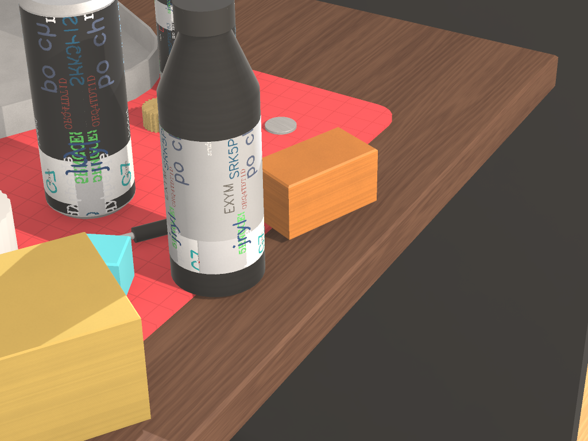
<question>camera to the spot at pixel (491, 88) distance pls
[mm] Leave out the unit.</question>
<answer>891</answer>
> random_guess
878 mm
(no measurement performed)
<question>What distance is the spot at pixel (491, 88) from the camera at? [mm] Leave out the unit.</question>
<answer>891</answer>
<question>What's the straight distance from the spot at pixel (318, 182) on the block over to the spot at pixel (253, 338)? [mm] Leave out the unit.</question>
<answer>108</answer>
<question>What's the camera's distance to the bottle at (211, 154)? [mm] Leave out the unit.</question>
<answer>642</answer>
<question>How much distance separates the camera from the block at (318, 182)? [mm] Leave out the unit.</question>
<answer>727</answer>
